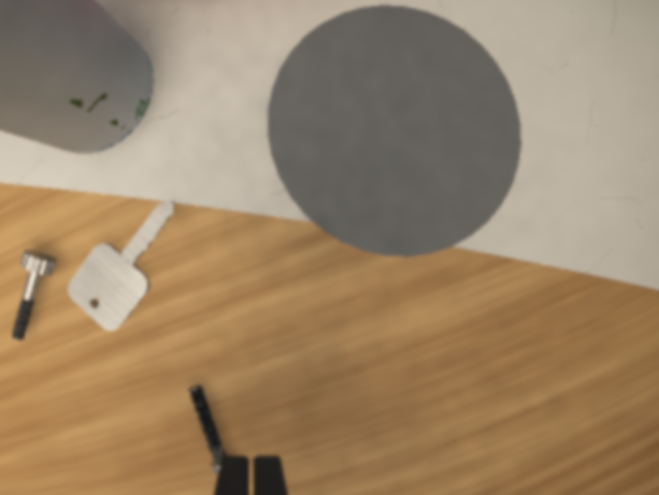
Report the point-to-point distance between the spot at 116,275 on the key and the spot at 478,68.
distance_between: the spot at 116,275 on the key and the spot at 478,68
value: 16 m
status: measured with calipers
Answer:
About 15.9 cm, going by the photo. Is 16 m a typo?
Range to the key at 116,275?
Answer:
18.5 cm
